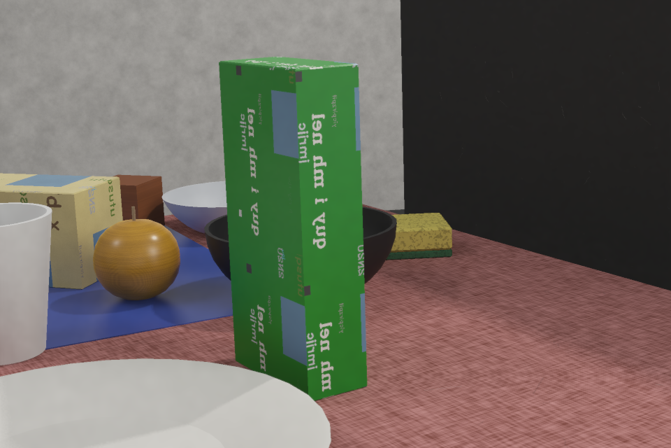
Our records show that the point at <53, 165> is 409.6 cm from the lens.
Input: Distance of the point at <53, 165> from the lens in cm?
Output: 409.6
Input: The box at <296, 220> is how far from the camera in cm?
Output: 58.2
